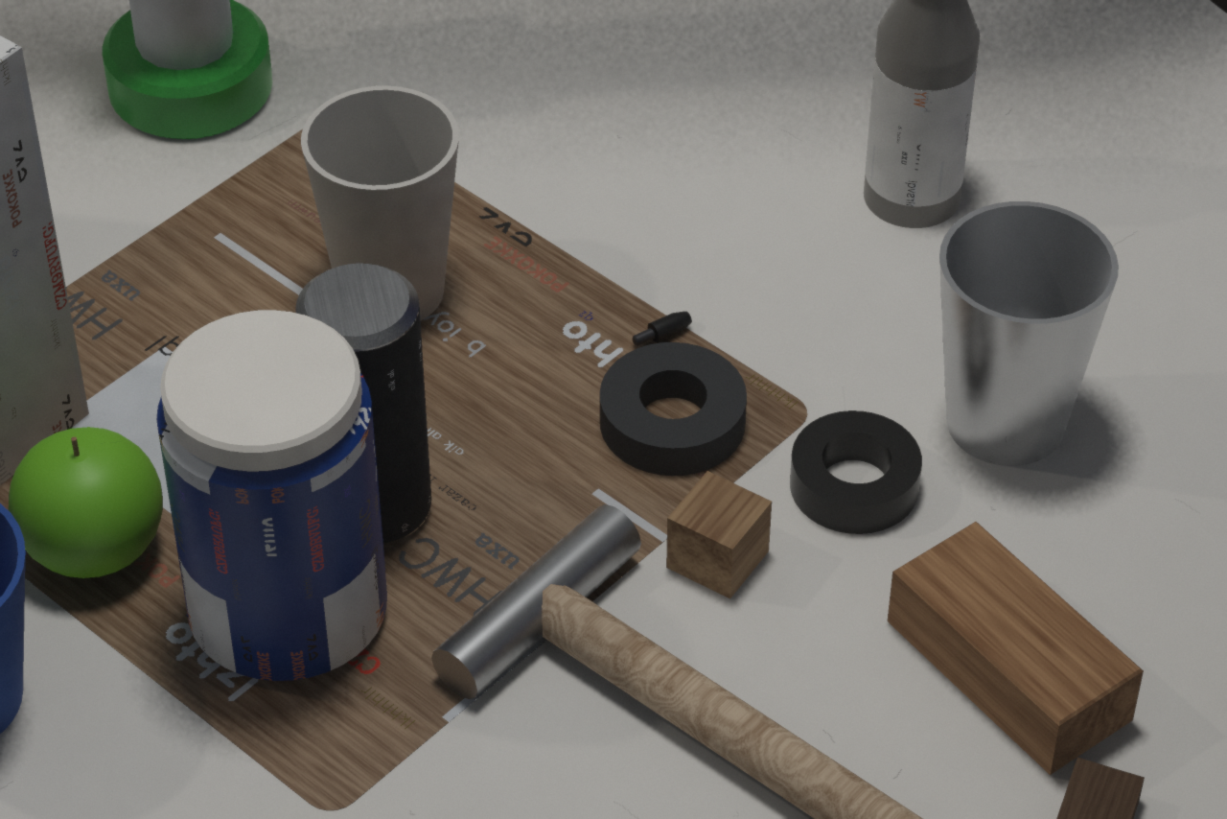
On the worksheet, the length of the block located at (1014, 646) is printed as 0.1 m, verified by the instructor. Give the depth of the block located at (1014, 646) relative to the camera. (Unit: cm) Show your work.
True size = 10.0 cm, as given
Opposite edges: (919, 555), (1109, 735)
Size in the image = √((1109 − 919)² + (735 − 555)²) = 262 px
Focal length ≈ 2930 px
Depth = focal length × true size / size in the image = 2930 × 10.0 / 262 = 111.8 cm
